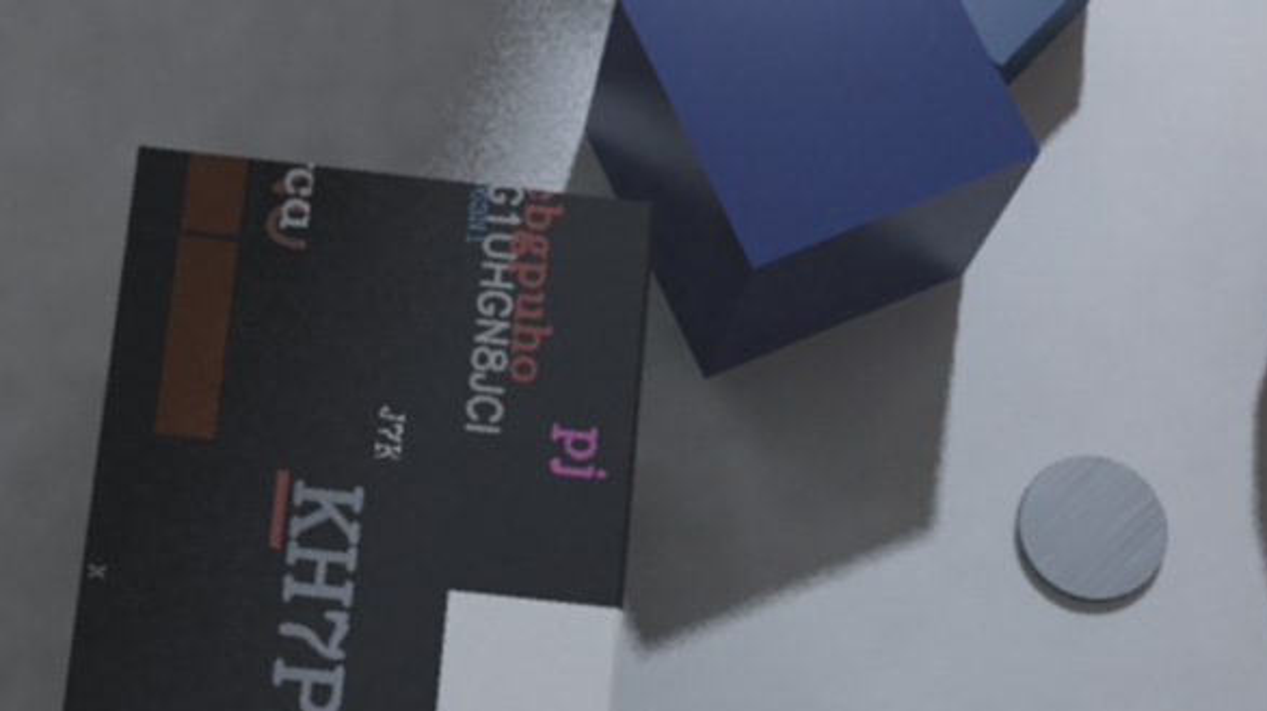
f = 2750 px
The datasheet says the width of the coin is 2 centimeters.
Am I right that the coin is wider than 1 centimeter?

Yes

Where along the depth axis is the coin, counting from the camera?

The coin has a depth from the camera of 36 centimeters.

